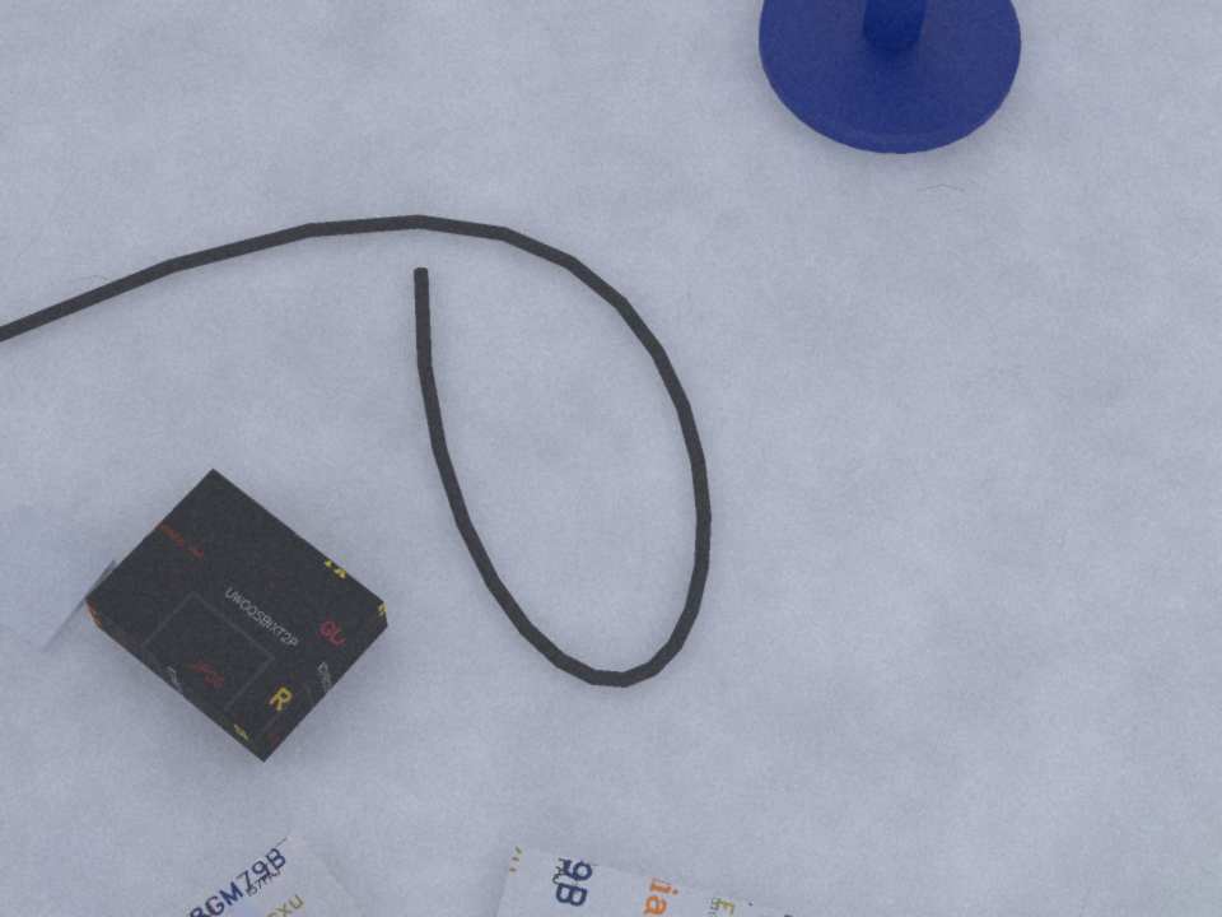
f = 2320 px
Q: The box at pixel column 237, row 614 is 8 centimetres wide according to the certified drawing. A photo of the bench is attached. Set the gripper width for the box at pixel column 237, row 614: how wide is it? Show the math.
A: Real size ~ 8.0 cm (your figure)
So the width is 8.0 cm.
